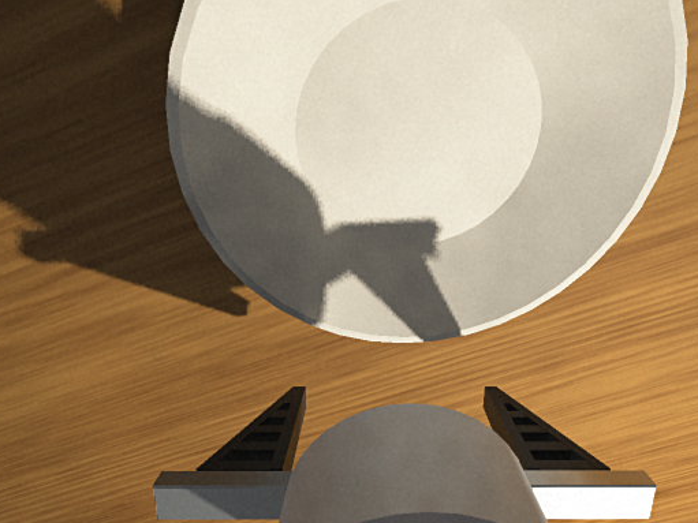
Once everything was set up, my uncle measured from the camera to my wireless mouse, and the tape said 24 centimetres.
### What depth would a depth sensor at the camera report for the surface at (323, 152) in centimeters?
13.9 cm

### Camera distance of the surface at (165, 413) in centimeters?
21.5 cm

